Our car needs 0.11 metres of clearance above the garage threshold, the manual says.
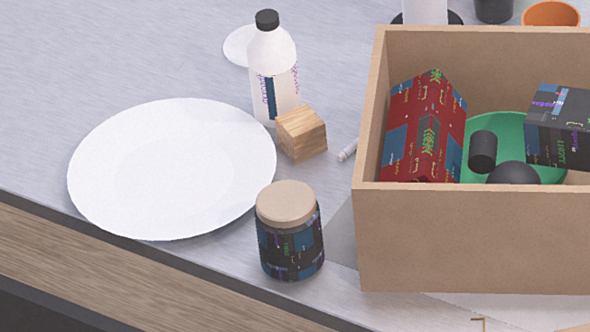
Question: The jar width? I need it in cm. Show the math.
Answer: Depth ≈ 299.2 cm
Endpoints: (257, 234), (321, 227)
Span in the image = √((321 − 257)² + (234 − 227)²) = 64 px
Focal length ≈ 2510 px
Physical span = depth × span in the image ÷ focal length = 299.2 × 64 ÷ 2510 = 7.6 cm
